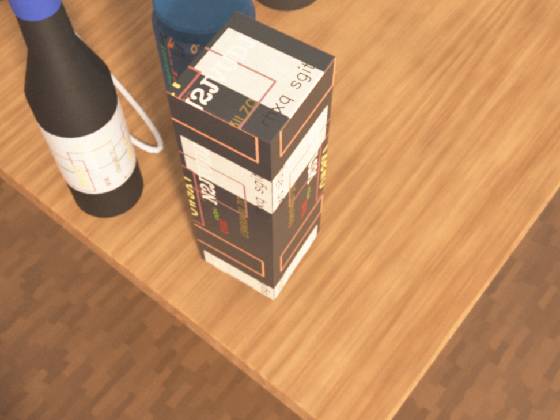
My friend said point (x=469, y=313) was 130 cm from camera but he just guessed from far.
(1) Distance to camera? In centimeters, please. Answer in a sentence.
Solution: The camera sees point (x=469, y=313) at a depth of 147.3cm.
